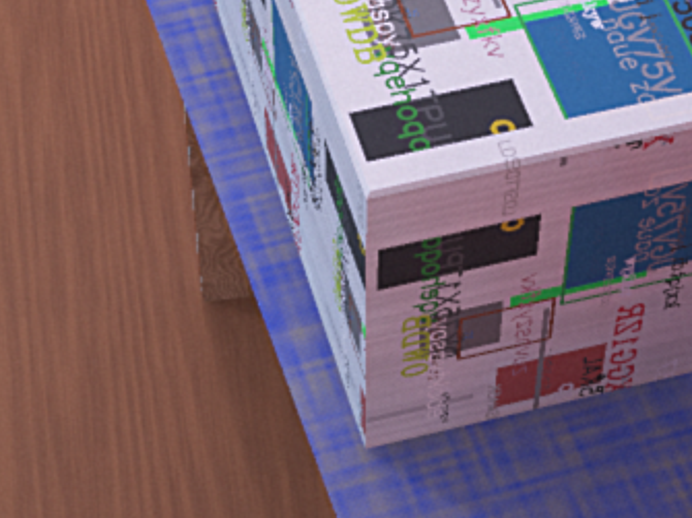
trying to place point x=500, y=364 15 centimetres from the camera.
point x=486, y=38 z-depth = 34 centimetres
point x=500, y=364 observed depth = 36 centimetres
